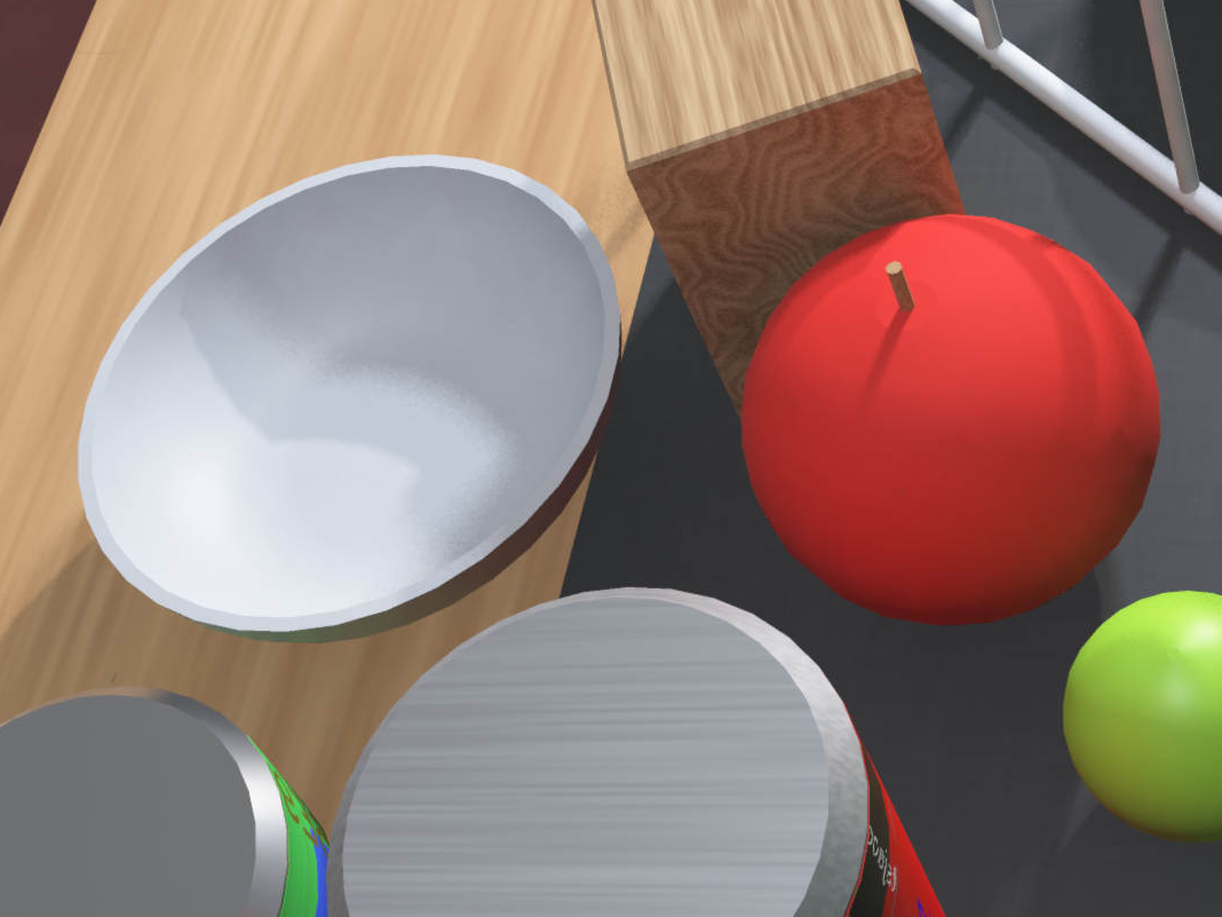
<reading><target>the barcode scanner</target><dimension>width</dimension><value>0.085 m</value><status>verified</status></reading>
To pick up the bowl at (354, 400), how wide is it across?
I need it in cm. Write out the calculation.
Depth ≈ 49.8 cm
Endpoints: (130, 582), (582, 220)
Span in pixels = √((582 − 130)² + (582 − 220)²) = 579 px
Focal length ≈ 2600 px
Real span = depth × span in pixels / focal length = 49.8 × 579 / 2600 = 11.1 cm
